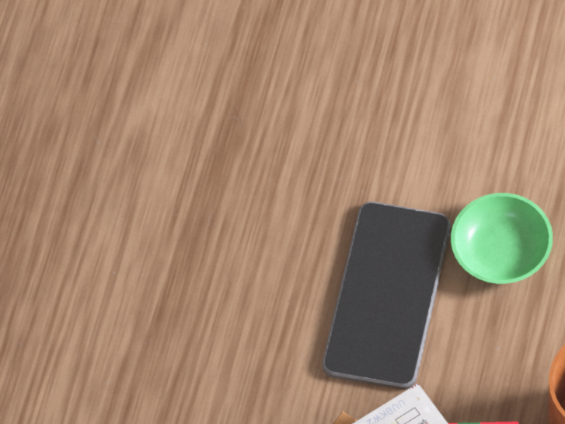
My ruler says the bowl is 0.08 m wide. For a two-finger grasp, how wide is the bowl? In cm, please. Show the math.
True span ≈ 8.0 cm (as stated)
So the width is 8.0 cm.
